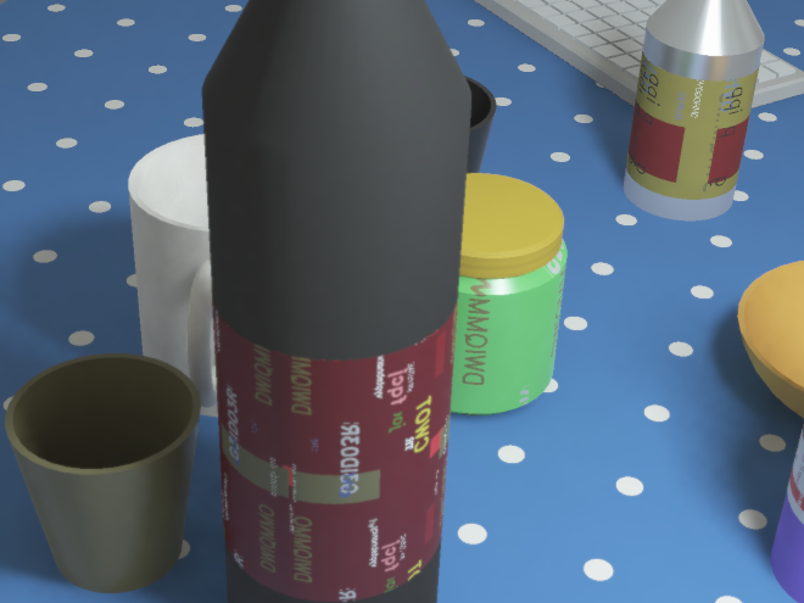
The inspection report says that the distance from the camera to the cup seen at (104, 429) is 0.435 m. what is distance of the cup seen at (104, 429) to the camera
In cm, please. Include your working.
Depth = 43.5 cm (your figure)
Answer: 43.5 cm
